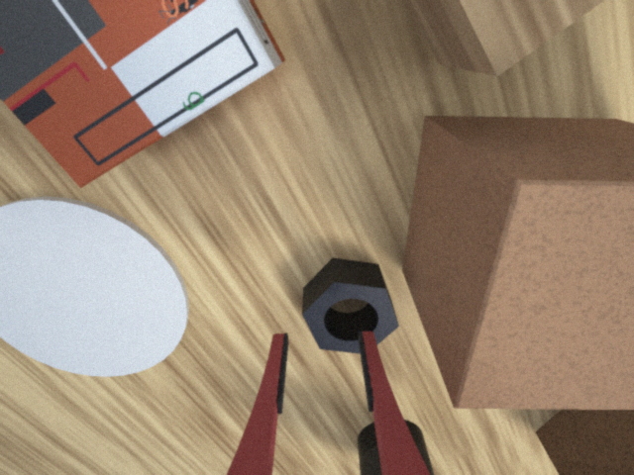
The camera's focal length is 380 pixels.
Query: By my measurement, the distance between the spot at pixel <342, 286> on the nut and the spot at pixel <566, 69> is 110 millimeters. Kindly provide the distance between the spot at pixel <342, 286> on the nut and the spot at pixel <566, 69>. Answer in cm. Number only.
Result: 11
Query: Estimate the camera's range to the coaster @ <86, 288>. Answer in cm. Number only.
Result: 16.7
